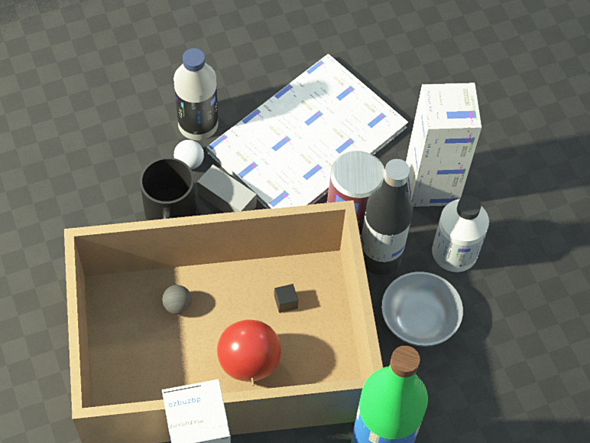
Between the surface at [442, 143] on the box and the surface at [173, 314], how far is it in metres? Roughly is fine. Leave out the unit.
0.4

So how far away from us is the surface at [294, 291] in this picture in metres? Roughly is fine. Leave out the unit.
1.6

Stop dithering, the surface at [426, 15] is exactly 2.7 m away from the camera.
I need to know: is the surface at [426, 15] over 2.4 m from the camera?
Yes

